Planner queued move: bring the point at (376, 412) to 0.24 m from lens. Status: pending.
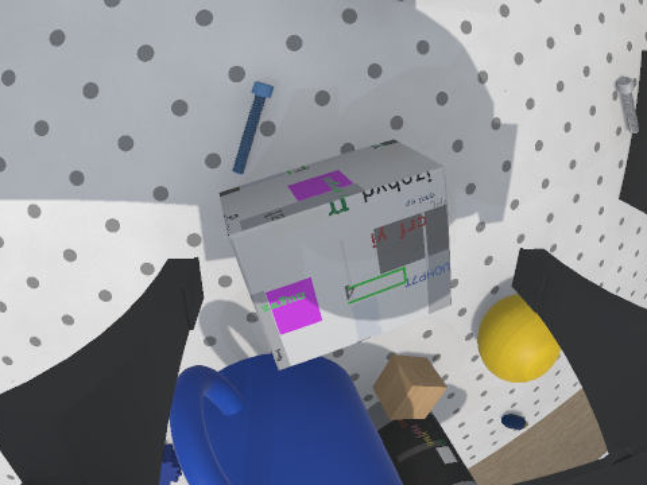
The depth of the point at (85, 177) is 0.115 m.
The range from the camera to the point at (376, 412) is 0.2 m.
